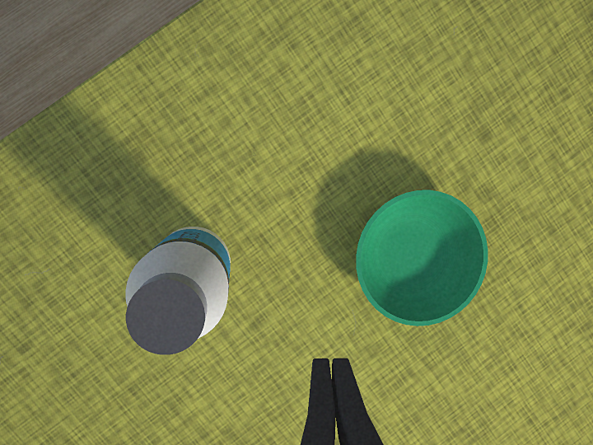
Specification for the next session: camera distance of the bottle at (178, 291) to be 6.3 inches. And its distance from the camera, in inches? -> 7.2 inches
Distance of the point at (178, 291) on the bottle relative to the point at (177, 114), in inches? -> 5.7 inches
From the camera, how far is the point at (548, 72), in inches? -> 12.4 inches
